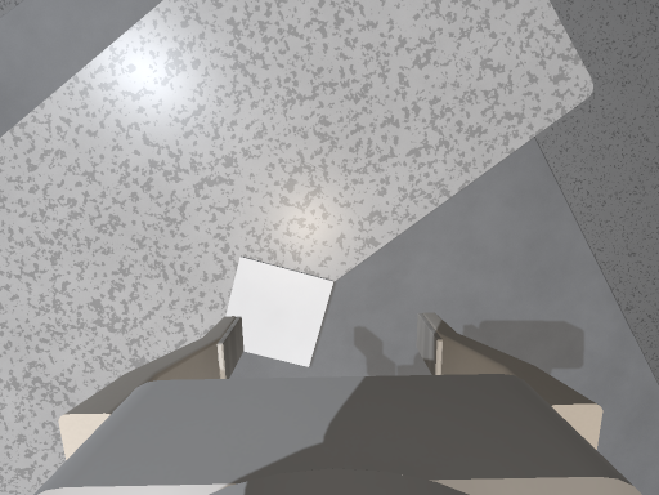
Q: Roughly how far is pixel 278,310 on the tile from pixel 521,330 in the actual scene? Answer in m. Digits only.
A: 0.223
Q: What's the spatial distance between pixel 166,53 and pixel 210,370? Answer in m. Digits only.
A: 0.245
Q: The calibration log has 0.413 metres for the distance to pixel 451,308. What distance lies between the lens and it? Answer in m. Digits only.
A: 0.413
